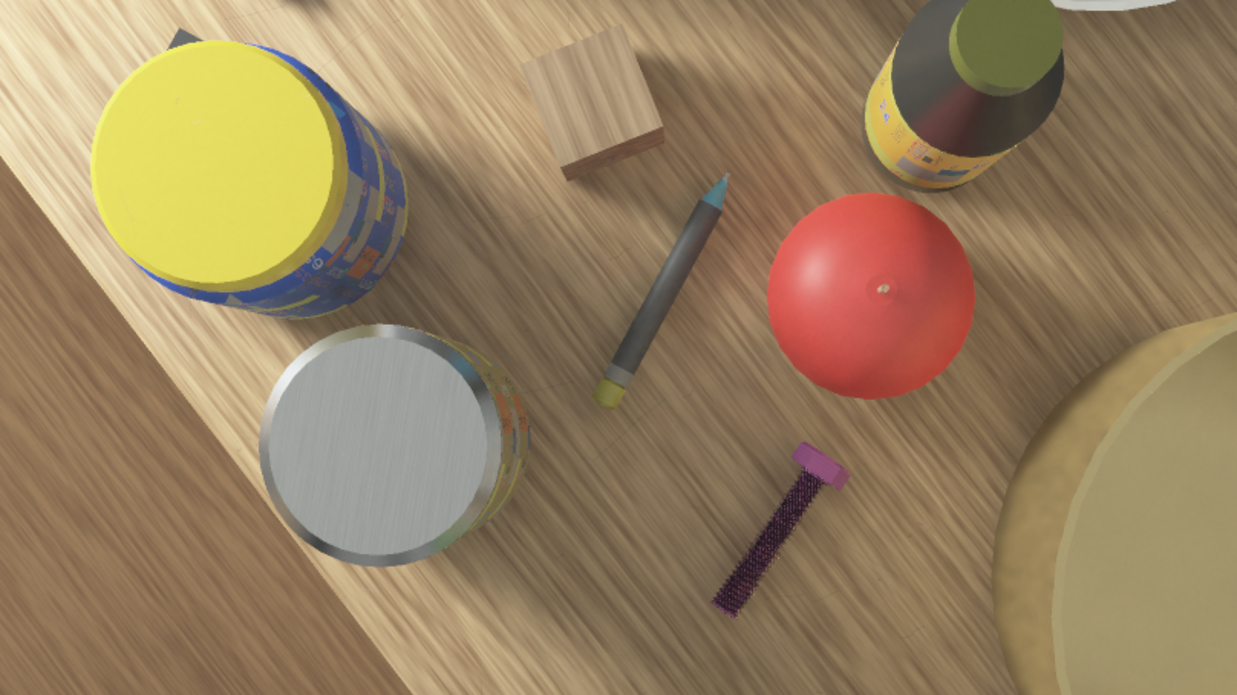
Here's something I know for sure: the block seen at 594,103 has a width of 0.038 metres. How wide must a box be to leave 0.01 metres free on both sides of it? Going by the figure you gave, it's 0.058 metres.
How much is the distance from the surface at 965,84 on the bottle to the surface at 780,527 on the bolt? I get 0.186 metres.
